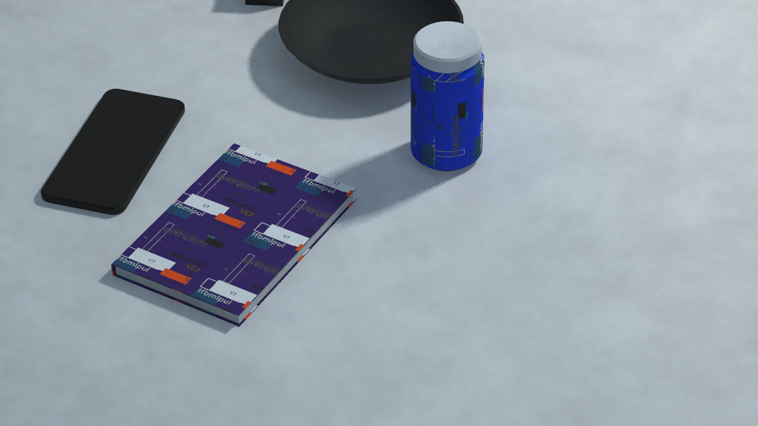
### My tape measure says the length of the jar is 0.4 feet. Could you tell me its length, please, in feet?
0.4

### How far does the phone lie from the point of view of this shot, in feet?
6

